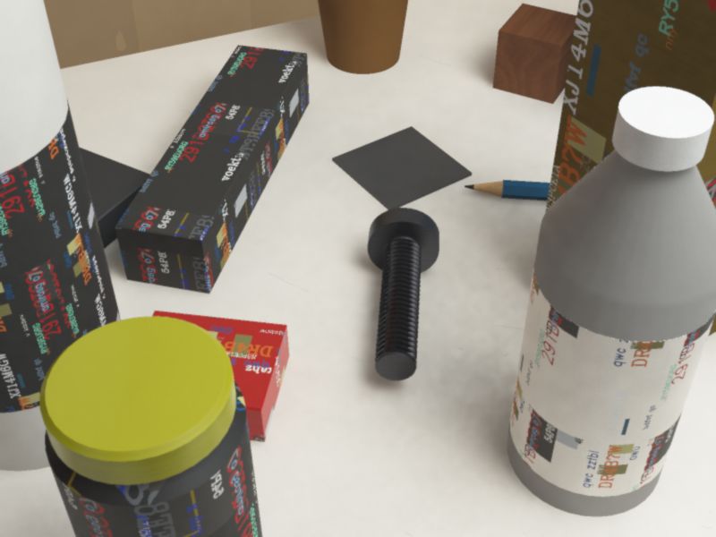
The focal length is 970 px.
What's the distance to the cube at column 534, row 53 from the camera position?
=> About 63 centimetres
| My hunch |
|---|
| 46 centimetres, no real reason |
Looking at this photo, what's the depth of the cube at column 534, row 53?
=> About 63 centimetres
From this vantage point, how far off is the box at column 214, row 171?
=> About 52.8 centimetres
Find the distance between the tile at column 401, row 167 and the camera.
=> About 59.1 centimetres
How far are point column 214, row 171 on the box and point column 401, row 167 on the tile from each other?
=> About 12.3 centimetres
